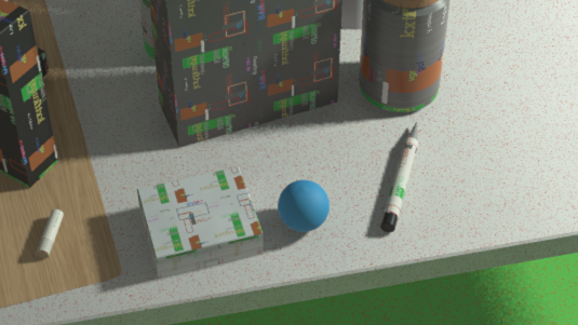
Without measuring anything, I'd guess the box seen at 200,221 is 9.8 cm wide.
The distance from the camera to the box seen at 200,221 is 95.1 cm.
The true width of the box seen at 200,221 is 8.8 cm.
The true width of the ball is 4.1 cm.
